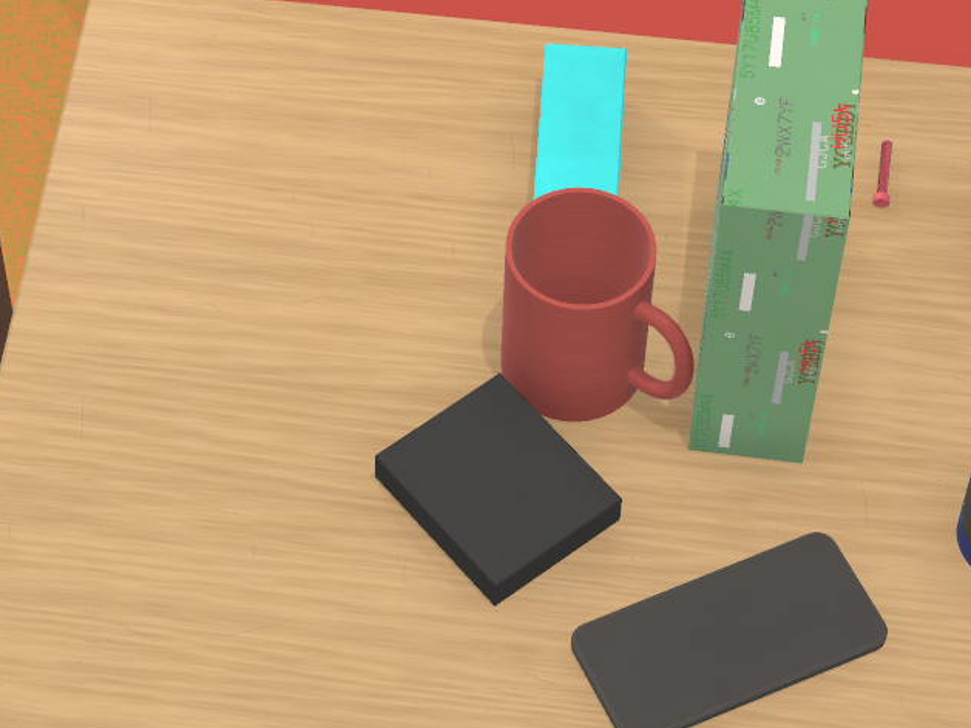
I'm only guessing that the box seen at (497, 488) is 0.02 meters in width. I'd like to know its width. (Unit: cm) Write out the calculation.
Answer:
Distance ≈ 166.6 cm
Edge pixels: (433, 417), (563, 558)
Apparent span = √((563 − 433)² + (558 − 417)²) = 192 px
Focal length ≈ 3170 px
Real span = distance × apparent span / focal length = 166.6 × 192 / 3170 = 10.1 cm
